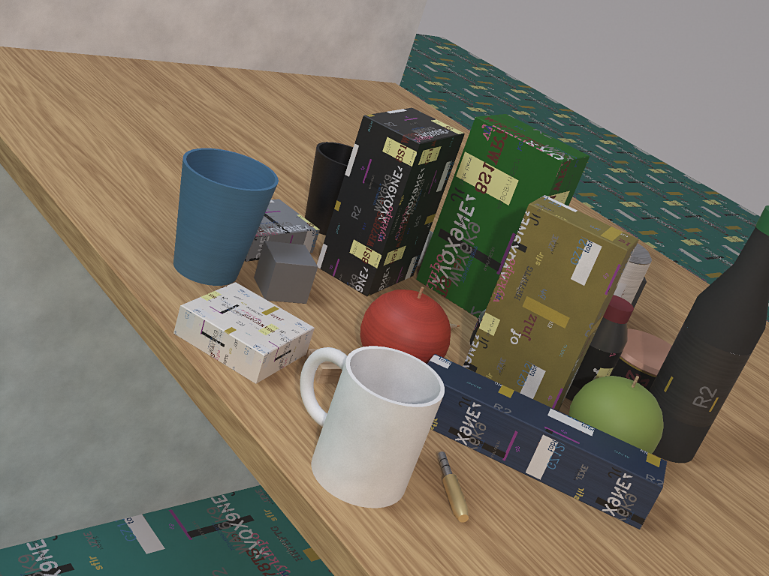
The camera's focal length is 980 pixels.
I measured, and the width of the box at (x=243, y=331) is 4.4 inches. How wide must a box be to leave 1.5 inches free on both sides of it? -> That comes to 7.4 inches.
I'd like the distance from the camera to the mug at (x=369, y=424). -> Depth: 29.4 inches.
